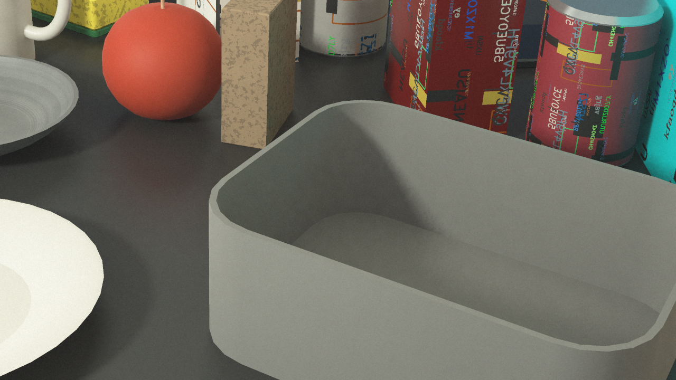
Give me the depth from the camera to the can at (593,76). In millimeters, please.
around 694mm
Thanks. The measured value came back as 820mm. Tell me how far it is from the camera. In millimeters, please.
820mm
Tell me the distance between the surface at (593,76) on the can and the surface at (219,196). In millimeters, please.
around 330mm
